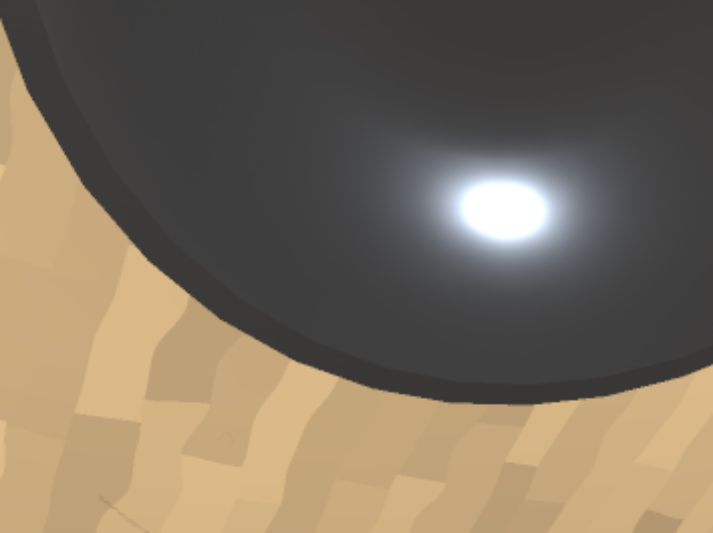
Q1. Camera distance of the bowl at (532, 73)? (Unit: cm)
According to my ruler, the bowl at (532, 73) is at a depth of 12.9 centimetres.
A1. 12.9 centimetres

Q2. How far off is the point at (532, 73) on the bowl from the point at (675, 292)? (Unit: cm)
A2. 3.2 centimetres

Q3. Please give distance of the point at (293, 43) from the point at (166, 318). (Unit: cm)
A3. 4.4 centimetres

